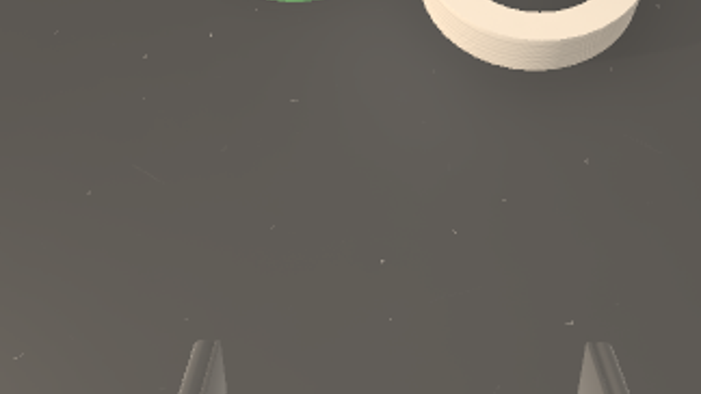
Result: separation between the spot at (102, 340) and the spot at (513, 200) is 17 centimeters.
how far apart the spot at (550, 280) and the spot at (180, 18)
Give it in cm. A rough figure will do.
Straight line: 21 centimeters.
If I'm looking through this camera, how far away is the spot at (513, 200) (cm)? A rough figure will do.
31 centimeters.
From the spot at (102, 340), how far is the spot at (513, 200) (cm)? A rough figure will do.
Based on your figure, 17 centimeters.
